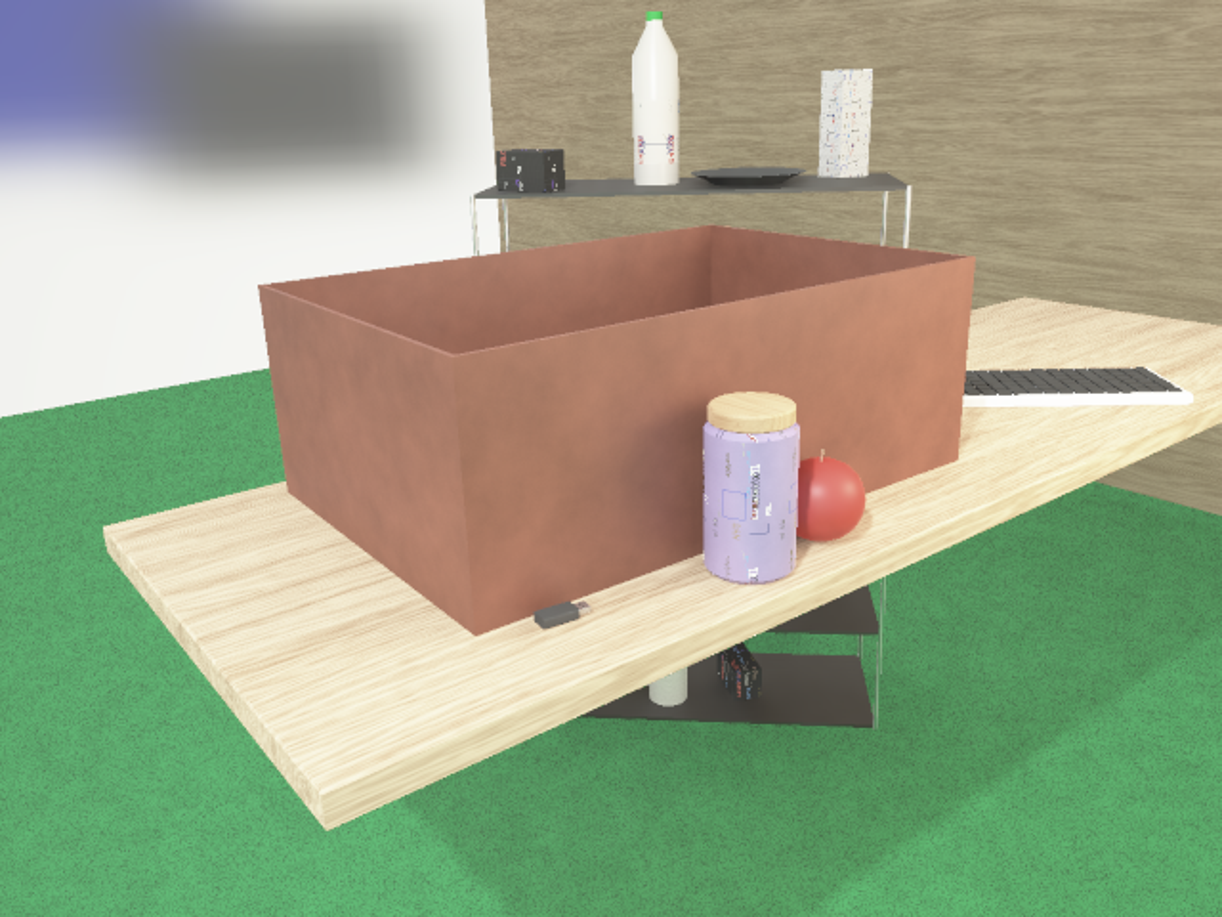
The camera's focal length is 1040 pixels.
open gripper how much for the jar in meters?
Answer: Roughly 0.074 m
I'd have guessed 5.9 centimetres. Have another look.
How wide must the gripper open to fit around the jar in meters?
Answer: Roughly 0.074 m
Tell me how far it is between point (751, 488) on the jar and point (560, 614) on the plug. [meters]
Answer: Roughly 0.181 m
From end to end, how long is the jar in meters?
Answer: Roughly 0.157 m
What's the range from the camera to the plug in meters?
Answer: Roughly 0.808 m
